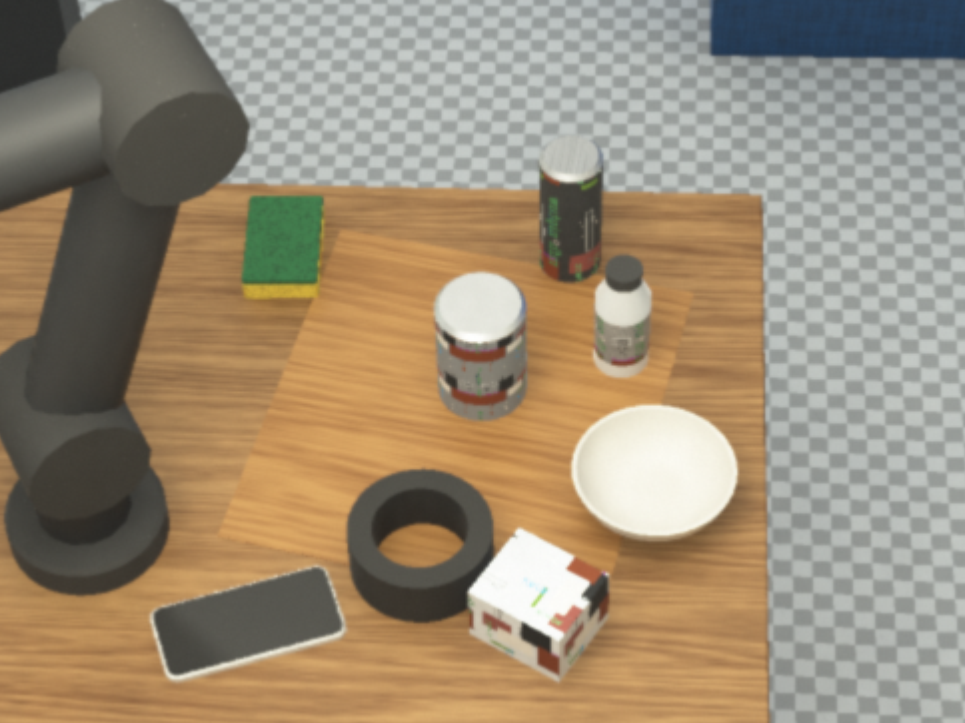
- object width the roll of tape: 0.11 m.
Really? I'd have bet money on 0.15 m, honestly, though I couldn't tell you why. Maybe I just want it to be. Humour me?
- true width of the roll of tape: 0.11 m.
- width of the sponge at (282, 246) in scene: 0.07 m.
